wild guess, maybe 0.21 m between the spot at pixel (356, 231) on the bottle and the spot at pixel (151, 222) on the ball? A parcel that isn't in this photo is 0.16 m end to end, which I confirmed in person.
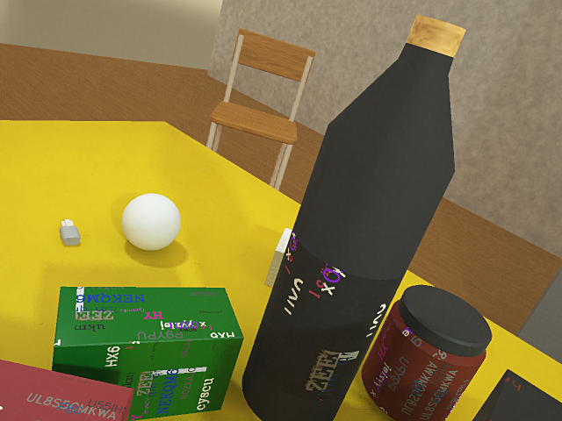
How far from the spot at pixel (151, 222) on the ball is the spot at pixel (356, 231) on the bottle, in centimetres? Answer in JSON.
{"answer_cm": 27.9}

